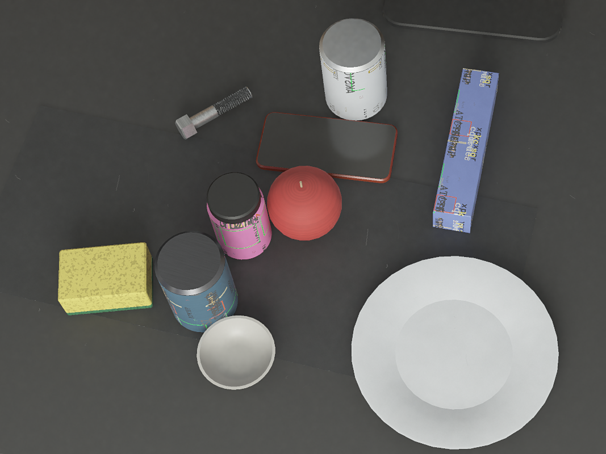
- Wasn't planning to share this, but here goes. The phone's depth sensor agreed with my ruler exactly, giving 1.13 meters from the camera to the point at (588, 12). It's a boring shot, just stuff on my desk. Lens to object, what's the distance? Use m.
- 1.13 meters
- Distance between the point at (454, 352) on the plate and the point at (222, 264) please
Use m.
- roughly 0.2 meters
